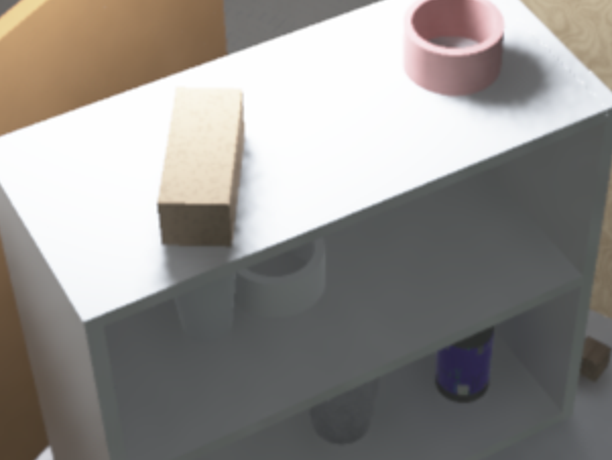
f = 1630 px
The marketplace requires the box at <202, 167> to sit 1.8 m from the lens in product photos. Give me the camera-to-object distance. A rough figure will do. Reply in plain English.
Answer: I'd say 1.3 m.
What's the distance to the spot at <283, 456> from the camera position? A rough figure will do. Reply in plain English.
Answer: Around 1.7 m.
